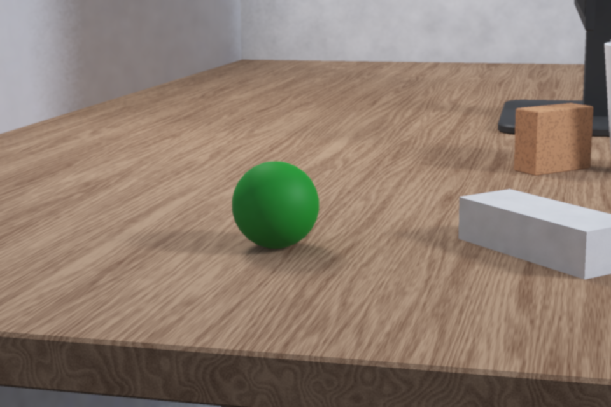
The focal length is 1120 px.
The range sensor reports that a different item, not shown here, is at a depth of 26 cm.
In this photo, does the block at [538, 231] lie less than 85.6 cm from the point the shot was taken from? yep
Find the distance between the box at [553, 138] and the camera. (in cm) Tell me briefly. Depth: 95.9 cm.
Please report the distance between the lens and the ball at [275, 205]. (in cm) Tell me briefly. 69.7 cm from the camera.
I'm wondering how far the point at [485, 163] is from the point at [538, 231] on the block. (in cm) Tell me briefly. About 34.1 cm.
